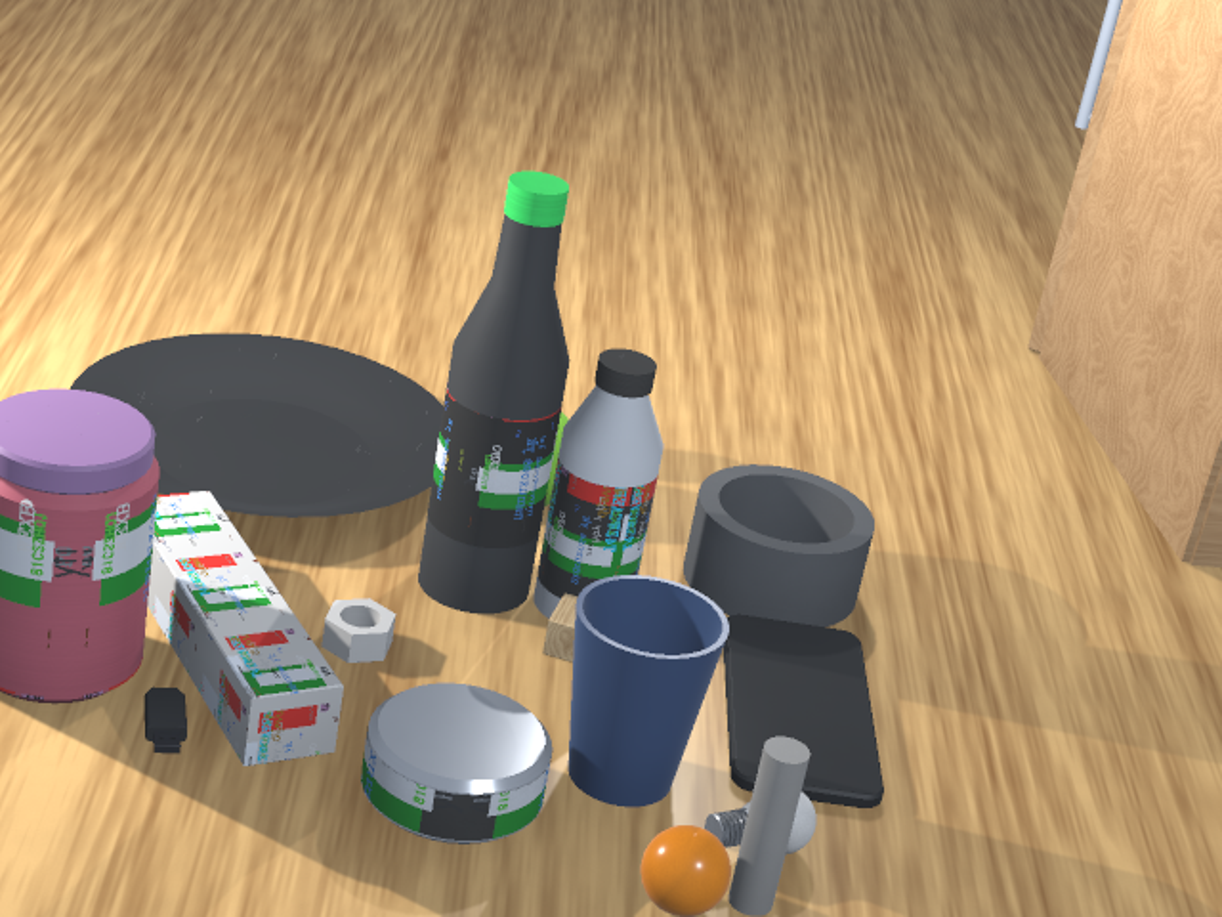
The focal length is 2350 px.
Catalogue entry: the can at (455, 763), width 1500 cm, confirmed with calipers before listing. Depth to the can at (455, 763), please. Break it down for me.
1500 cm can't be right, so I'll go by the picture.
Physical span: about 8.2 cm
Endpoints: (366, 750), (547, 776)
Apparent span = sqrt((547 - 366)^2 + (776 - 750)^2) = 183 px
Depth = focal length * physical span / apparent span = 2350 * 8.2 / 183 = 105.3 cm
